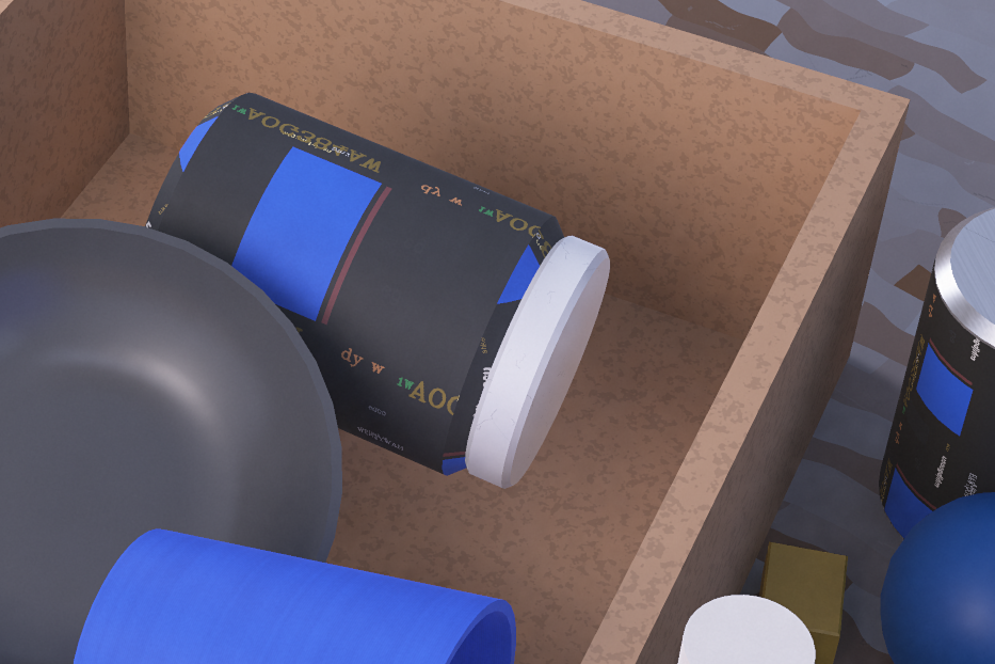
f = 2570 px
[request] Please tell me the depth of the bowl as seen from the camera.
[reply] roughly 75.7 cm
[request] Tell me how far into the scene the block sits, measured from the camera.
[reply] roughly 82.3 cm
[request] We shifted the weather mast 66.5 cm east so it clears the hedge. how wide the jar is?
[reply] roughly 7.4 cm
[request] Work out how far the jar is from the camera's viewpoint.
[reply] roughly 75.5 cm
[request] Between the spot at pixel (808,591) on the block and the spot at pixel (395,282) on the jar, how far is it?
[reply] roughly 18.1 cm
